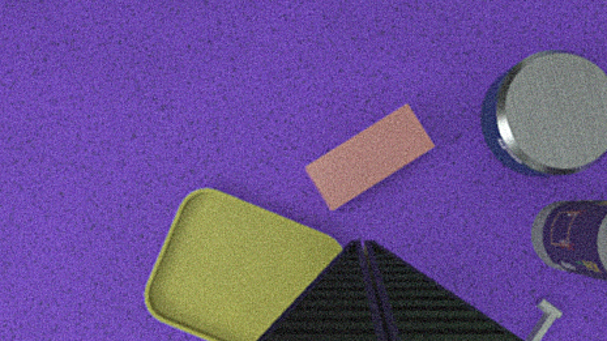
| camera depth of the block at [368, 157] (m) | 0.301 |
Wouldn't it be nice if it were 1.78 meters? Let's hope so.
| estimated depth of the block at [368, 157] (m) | 0.301 |
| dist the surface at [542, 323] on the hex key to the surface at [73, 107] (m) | 0.368 |
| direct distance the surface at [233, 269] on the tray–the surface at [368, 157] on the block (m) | 0.123 |
